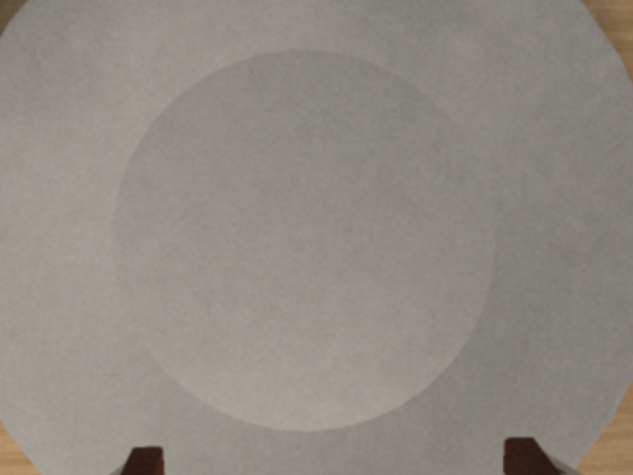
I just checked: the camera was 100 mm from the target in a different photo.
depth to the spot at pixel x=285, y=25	241 mm.
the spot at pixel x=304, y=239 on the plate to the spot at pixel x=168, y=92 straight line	74 mm.
